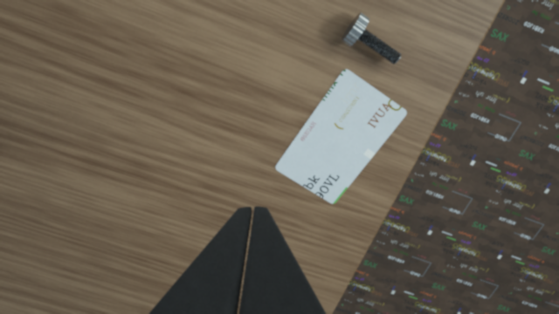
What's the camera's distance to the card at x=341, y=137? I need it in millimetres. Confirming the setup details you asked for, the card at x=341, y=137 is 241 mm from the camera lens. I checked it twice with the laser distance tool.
241 mm
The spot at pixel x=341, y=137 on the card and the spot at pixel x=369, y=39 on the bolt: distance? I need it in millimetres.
67 mm
